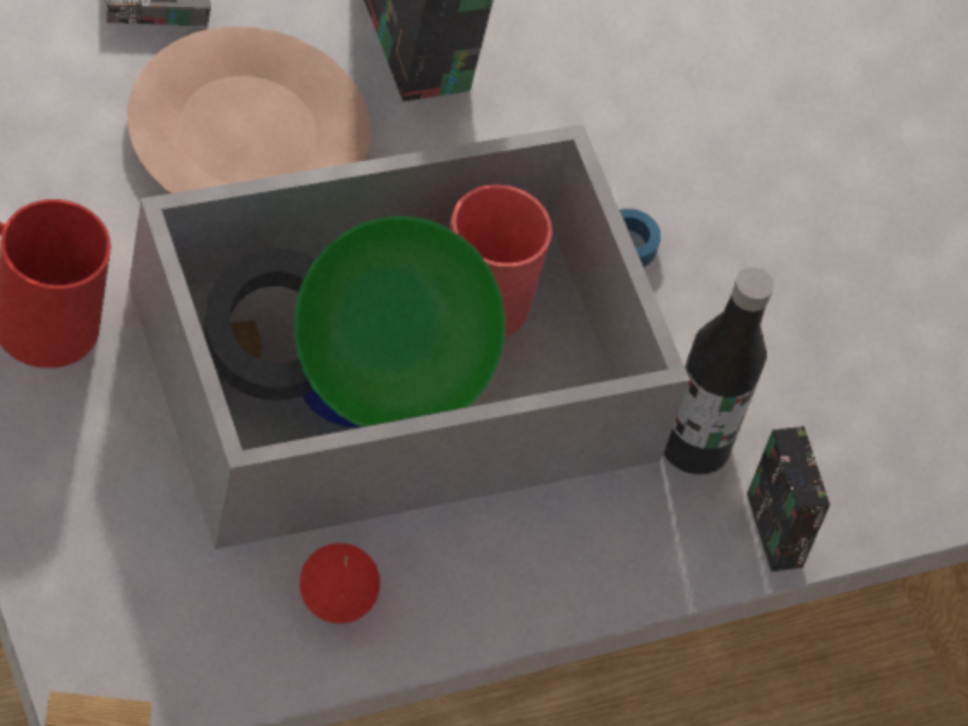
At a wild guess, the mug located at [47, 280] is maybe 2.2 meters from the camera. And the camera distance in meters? 3.14 meters
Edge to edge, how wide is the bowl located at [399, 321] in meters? 0.17 meters
